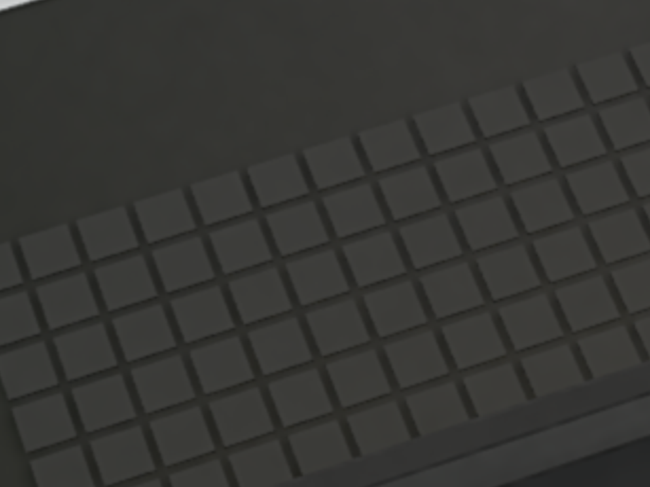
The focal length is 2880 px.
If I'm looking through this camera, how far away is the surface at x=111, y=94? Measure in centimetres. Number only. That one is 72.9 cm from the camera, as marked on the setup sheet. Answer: 72.9
